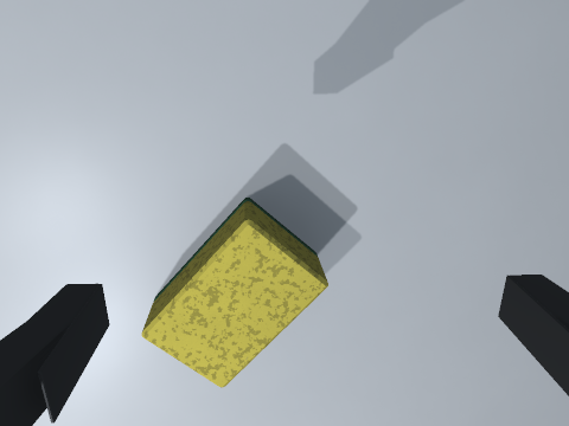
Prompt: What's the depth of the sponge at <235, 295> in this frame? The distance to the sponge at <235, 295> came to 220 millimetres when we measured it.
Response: 220 millimetres, as you mentioned.

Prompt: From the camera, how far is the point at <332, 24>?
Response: The camera is 217 millimetres from the point at <332, 24>.

